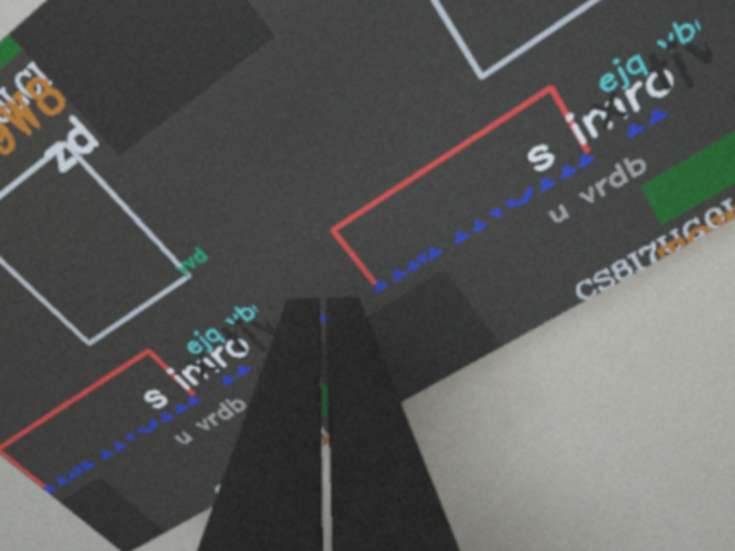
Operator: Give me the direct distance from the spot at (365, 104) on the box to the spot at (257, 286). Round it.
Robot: It comes to 6 centimeters.
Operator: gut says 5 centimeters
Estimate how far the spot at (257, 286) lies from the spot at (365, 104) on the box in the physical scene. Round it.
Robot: ~6 centimeters
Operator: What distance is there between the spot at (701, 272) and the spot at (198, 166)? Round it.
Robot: Looks like 21 centimeters.
